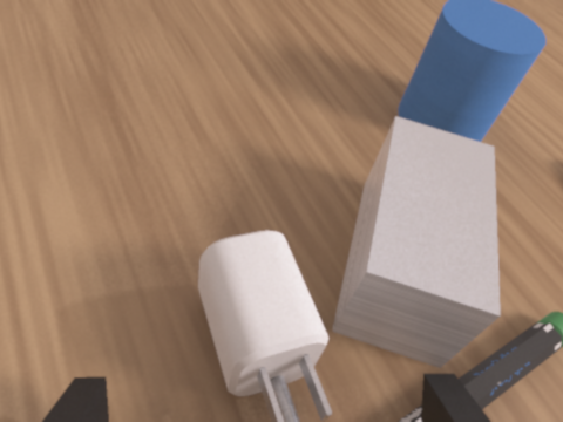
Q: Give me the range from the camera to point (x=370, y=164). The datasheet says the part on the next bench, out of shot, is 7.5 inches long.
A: 8.6 inches, roughly.
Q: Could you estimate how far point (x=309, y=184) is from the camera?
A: I'd estimate 8.1 inches.
